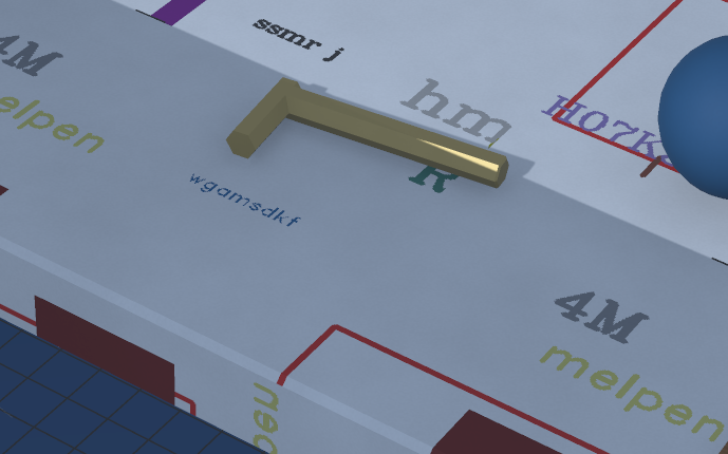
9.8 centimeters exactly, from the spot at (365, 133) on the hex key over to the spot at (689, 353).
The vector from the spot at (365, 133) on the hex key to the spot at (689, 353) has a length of 9.8 centimeters.
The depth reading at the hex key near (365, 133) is 58.5 centimeters.
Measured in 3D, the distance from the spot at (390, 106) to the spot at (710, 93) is 8.5 centimeters.
